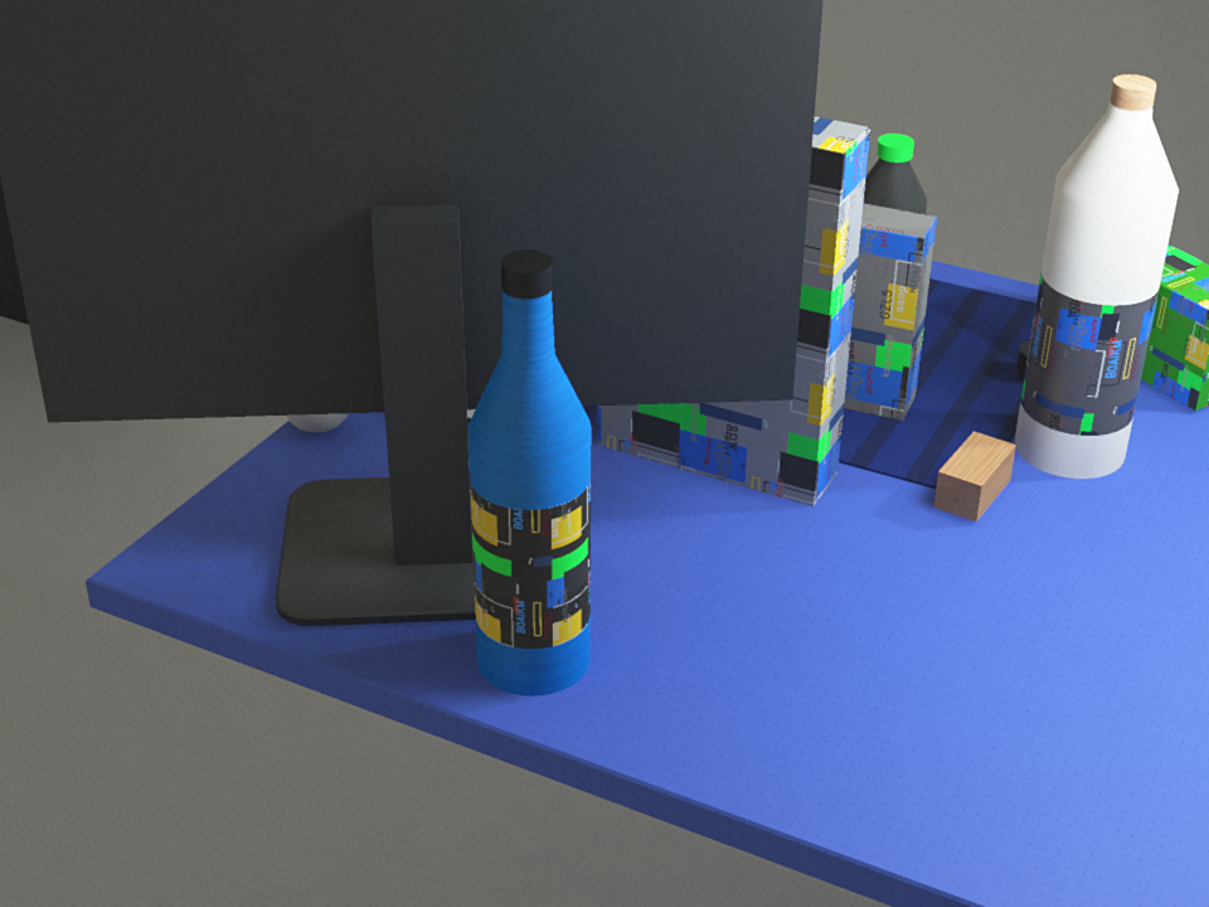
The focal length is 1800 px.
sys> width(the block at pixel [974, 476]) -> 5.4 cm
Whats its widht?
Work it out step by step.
Real size ~ 5.4 cm (given)
There's nothing to calculate: the width is 5.4 cm.
